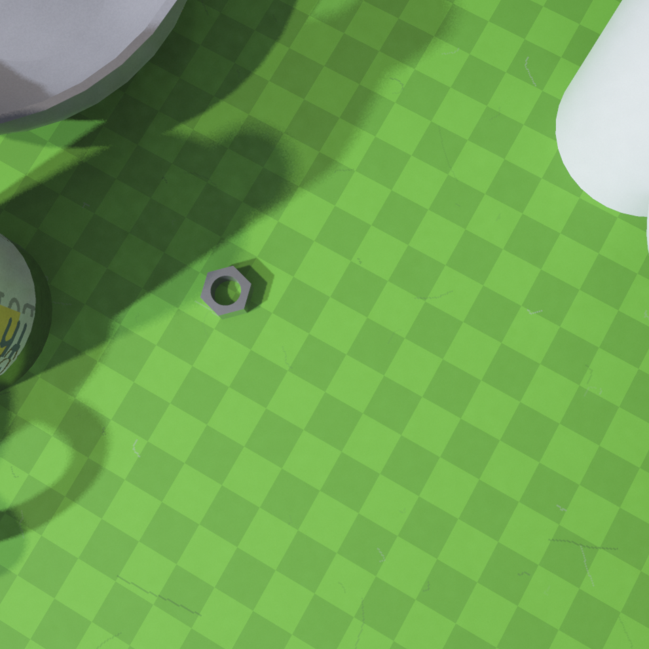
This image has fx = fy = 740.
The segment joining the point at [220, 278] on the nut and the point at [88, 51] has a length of 102 millimeters.
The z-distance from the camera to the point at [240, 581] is 254 millimeters.
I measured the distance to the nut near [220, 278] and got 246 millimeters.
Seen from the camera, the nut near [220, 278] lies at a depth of 246 millimeters.
